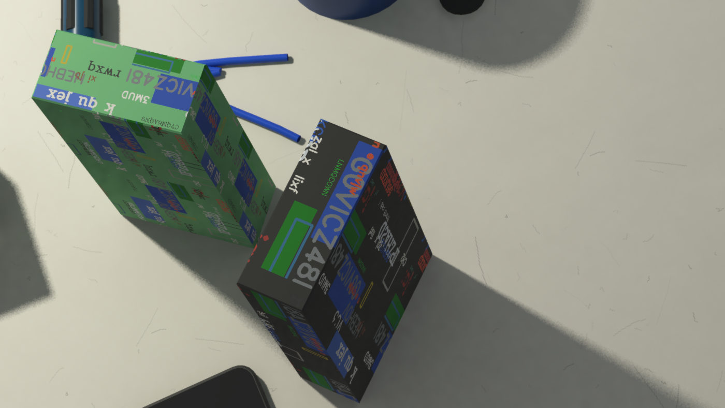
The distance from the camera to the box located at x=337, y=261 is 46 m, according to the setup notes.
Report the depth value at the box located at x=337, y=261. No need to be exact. Roughly 46 inches. The 46 m figure must have the wrong number or unit.
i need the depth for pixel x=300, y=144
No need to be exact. 54 inches.
